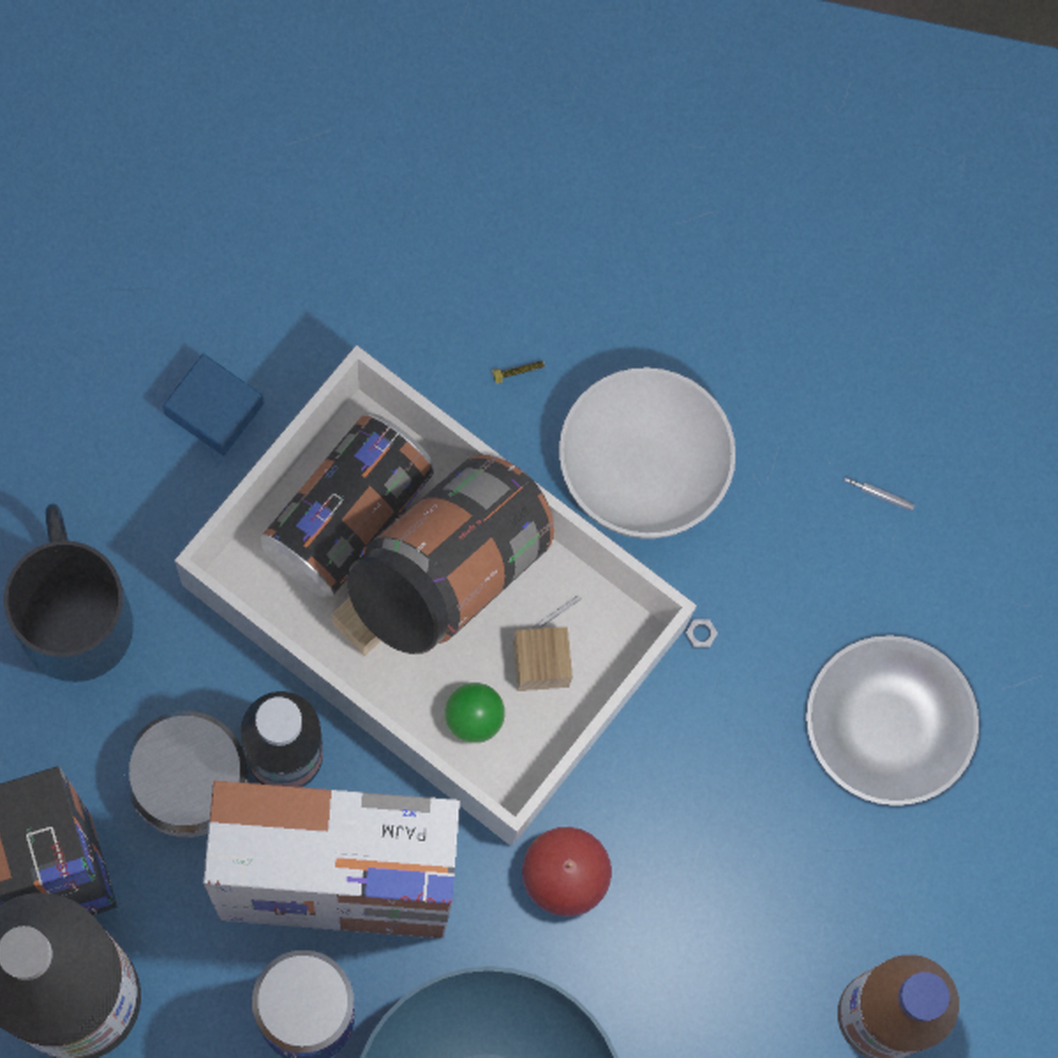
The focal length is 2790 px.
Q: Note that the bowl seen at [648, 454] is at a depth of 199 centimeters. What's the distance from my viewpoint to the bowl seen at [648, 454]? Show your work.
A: Depth ≈ 199.0 cm, as given
No estimate is needed, so the answer is 199.0 cm.
